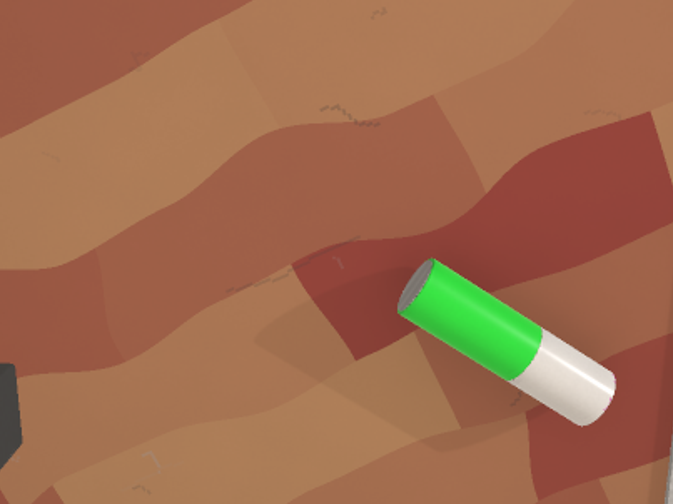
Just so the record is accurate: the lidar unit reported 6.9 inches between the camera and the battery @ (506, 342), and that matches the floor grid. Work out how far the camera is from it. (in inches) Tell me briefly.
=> You said it's 6.9 inches.
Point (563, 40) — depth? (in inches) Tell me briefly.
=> That's 6.8 inches.
